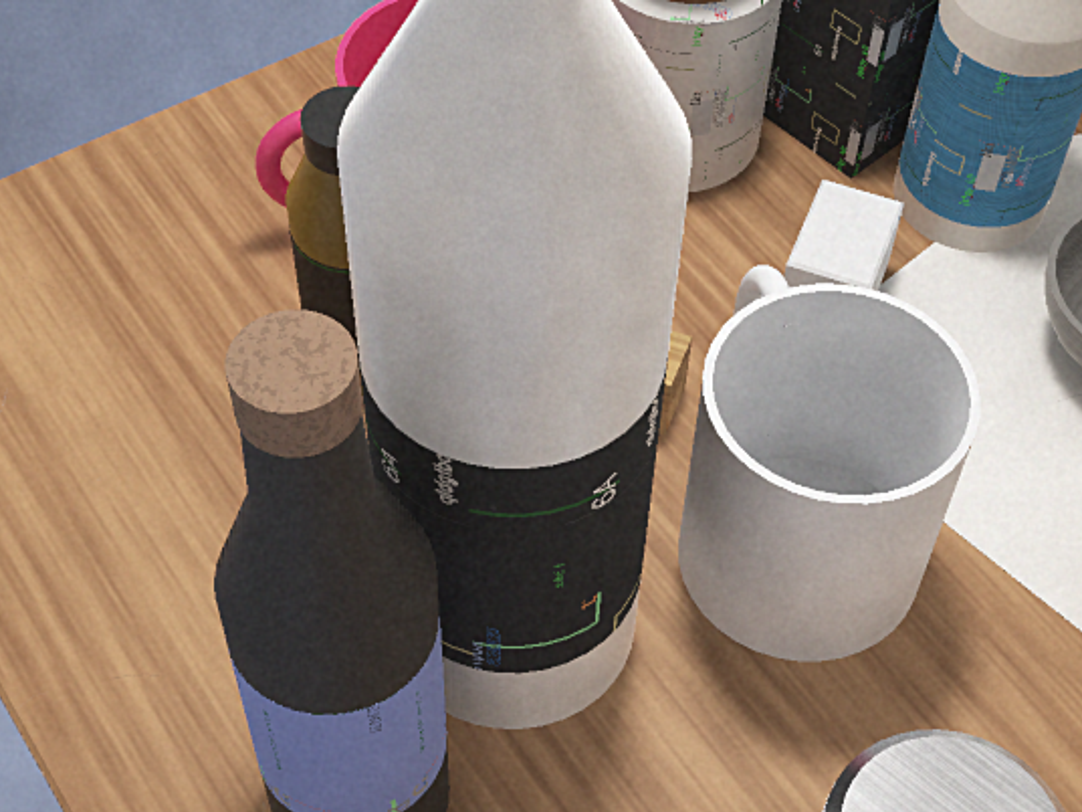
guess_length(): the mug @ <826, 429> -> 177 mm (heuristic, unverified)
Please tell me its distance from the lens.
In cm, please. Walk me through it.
Physical span ≈ 13.0 cm
Opposite edges: (756, 648), (875, 292)
Span in pixels = √((875 − 756)² + (648 − 292)²) = 375 px
Focal length ≈ 1770 px
Depth = focal length × physical span ÷ span in pixels = 1770 × 13.0 ÷ 375 = 61.4 cm
